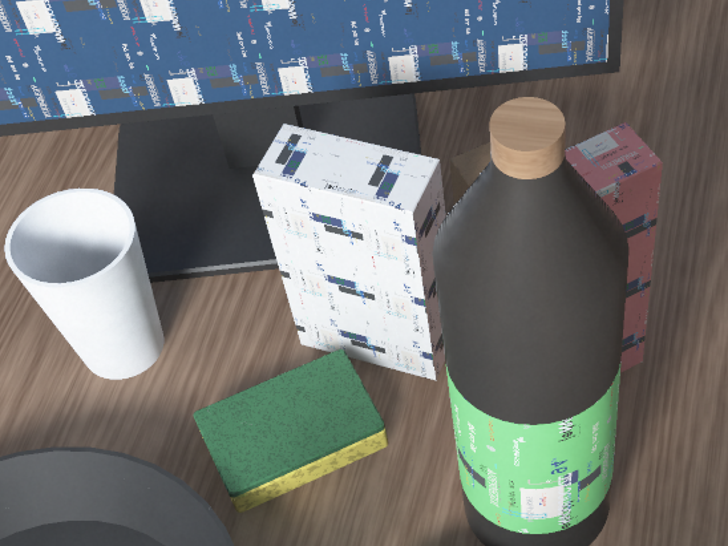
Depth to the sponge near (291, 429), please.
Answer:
Approximately 76 centimetres
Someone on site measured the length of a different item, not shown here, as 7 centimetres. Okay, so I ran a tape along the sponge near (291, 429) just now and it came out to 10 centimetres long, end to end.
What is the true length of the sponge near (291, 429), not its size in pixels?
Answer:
10 centimetres
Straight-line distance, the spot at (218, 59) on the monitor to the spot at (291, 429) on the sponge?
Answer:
Approximately 25 centimetres
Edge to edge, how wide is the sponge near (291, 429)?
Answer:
Approximately 7 centimetres
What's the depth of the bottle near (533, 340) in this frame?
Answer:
Approximately 56 centimetres
